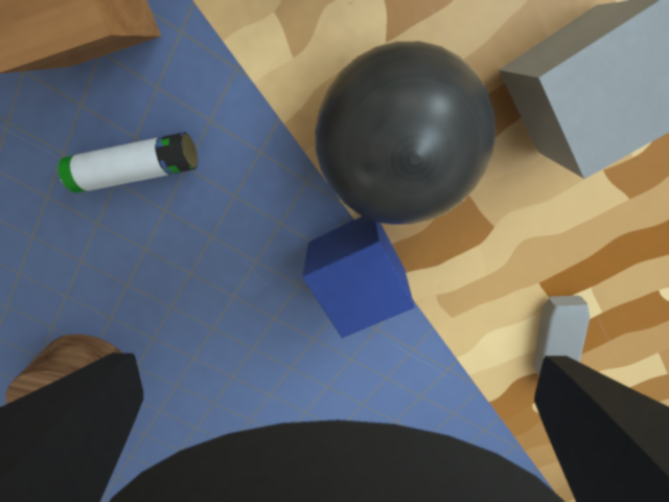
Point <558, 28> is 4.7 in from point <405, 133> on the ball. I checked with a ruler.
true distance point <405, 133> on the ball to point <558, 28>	4.7 in
